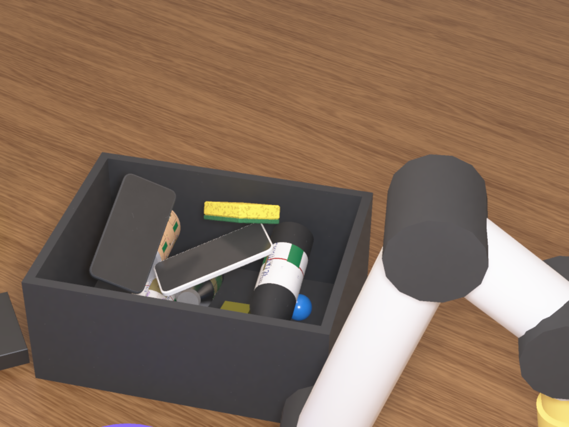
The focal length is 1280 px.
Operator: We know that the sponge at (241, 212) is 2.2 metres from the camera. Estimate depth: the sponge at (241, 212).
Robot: It's 2.2 metres, as stated.
